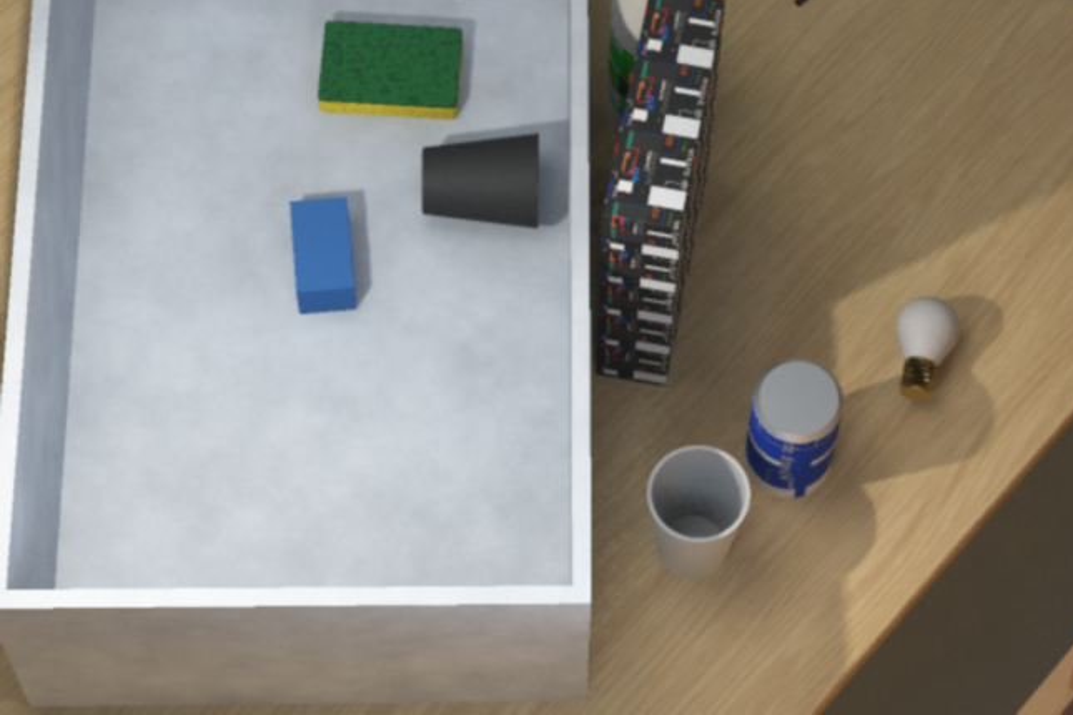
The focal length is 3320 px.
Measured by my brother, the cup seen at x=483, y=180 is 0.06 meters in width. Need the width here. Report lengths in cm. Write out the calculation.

Actual size ≈ 6.0 cm (given)
Answer: 6.0 cm
